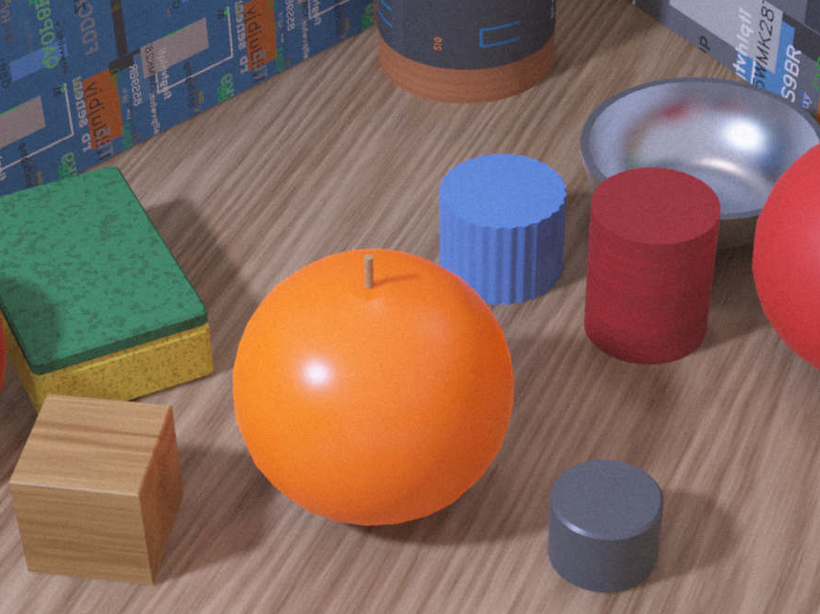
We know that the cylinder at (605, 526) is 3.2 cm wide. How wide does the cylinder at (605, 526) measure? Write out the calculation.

Actual size = 3.2 cm (given)
No estimate is needed, so the answer is 3.2 cm.
